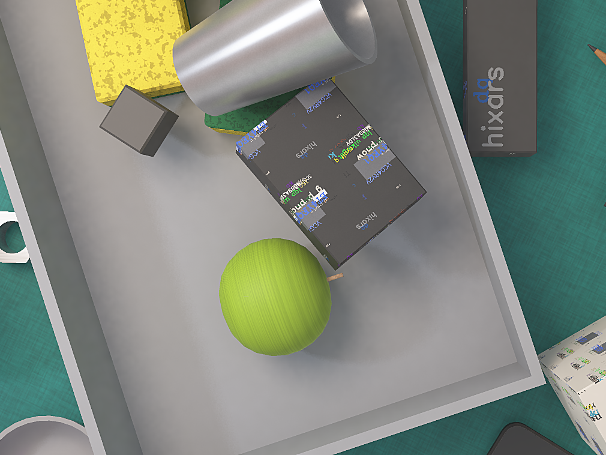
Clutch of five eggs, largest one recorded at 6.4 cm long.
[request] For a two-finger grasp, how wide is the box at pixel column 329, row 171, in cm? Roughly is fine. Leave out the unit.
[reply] 9
